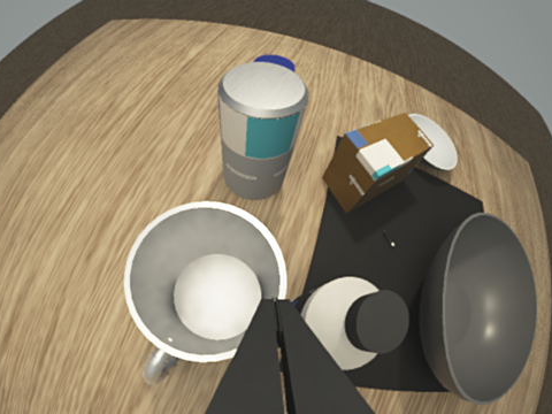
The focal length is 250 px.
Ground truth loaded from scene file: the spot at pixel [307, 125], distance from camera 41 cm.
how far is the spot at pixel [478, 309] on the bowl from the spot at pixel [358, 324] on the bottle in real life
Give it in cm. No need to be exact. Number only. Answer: 35
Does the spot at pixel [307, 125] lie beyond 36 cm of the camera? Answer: yes
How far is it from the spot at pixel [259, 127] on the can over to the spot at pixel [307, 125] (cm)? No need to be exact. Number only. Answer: 23
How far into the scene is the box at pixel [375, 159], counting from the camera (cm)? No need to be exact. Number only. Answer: 27
